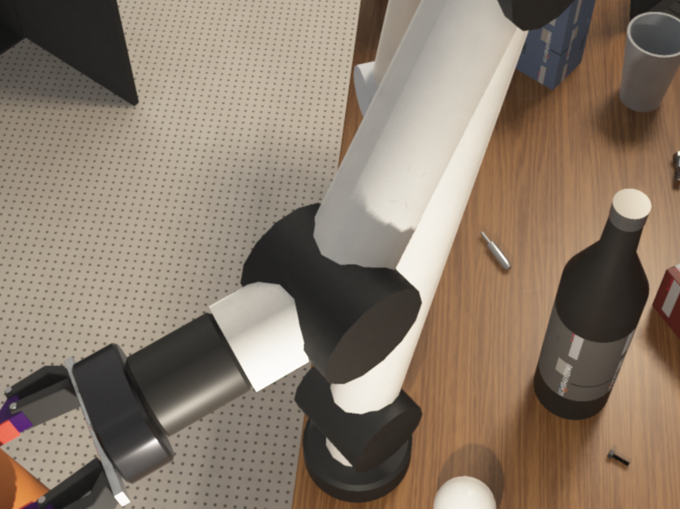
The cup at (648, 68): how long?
11.5 cm
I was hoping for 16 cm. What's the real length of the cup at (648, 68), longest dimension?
11.5 cm
